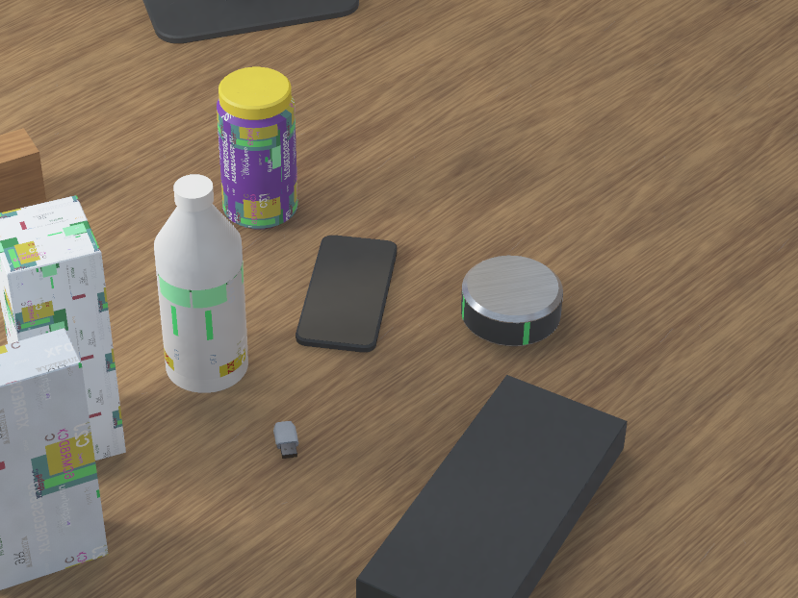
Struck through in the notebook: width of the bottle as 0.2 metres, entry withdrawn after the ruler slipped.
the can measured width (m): 0.08
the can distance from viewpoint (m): 1.5
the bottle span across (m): 0.07
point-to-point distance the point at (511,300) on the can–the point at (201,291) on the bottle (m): 0.27
